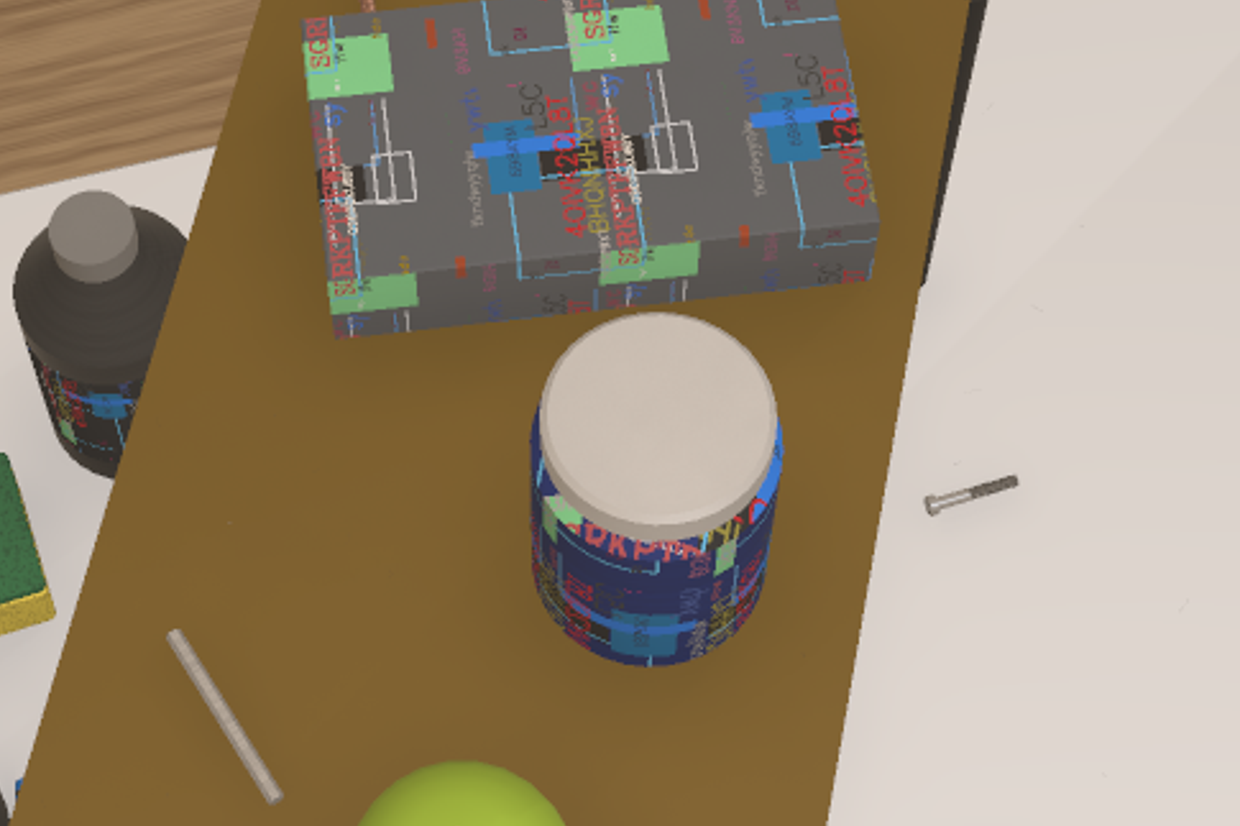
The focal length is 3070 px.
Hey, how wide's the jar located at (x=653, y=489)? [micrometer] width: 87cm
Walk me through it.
87cm can't be right, so I'll go by the picture.
Distance from the camera ≈ 85.5 cm
Opposite edges: (533, 489), (775, 489)
Apparent size = 775 − 533 = 242 px
True size = distance from the camera × apparent size ÷ focal length = 85.5 × 242 ÷ 3070 = 6.7 cm
